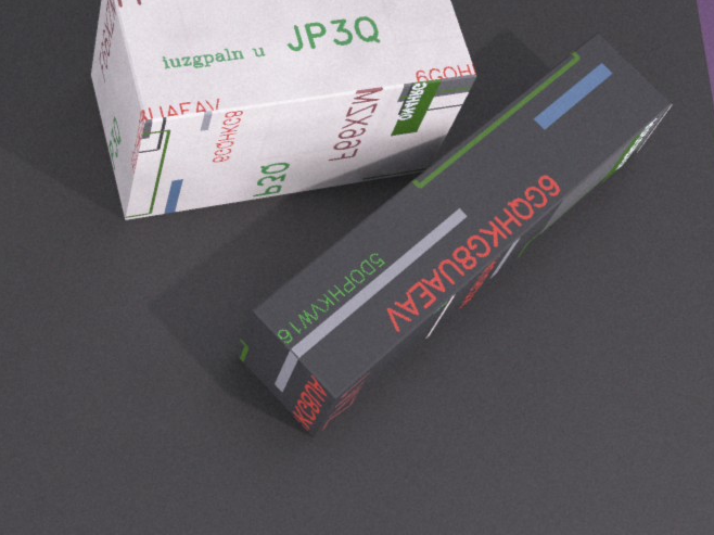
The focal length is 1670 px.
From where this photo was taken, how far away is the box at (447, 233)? 60.8 cm
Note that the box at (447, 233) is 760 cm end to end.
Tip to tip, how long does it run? 760 cm can't be right. It looks like about 19.3 cm.
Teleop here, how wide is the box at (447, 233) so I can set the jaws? 4.8 cm
